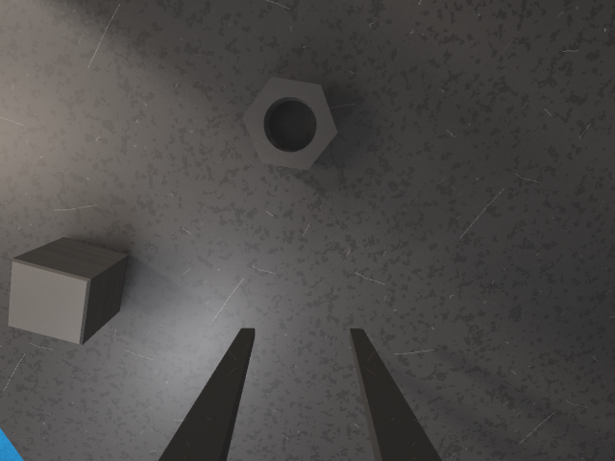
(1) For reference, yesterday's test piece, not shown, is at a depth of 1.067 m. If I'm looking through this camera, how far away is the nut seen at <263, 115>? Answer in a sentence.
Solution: I'd estimate 0.163 m.
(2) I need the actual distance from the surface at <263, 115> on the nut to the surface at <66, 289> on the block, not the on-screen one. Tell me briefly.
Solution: approx 0.125 m
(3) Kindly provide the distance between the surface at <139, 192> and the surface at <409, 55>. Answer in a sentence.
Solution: That's roughly 0.157 m.
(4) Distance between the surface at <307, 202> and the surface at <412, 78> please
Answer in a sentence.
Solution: My estimate is 0.081 m.
